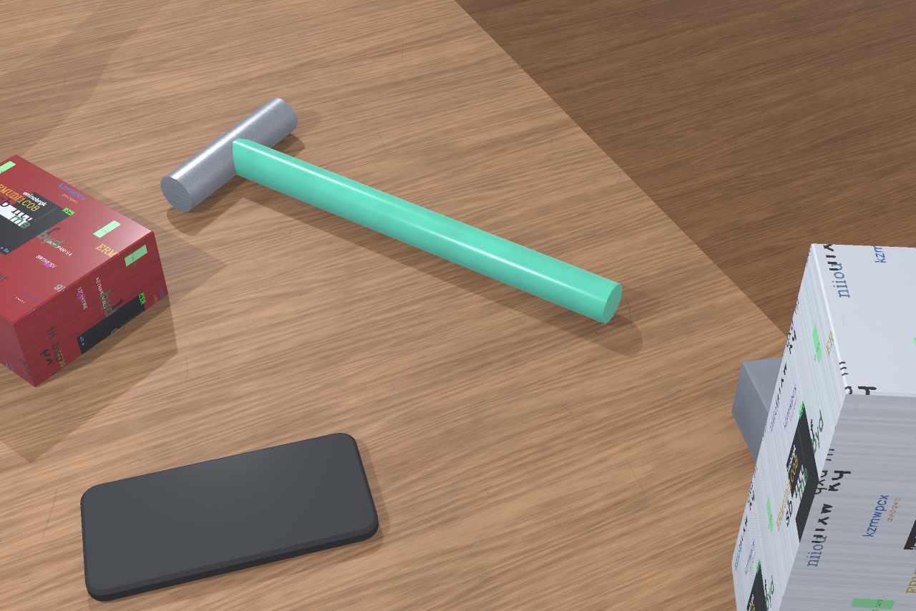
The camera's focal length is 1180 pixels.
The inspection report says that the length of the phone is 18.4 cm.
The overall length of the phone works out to 18.4 cm.
